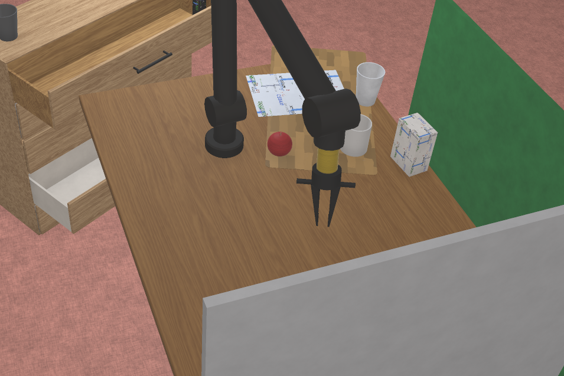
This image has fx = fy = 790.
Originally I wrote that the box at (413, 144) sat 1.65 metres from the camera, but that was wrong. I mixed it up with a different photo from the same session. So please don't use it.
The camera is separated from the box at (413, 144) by 2.15 metres.
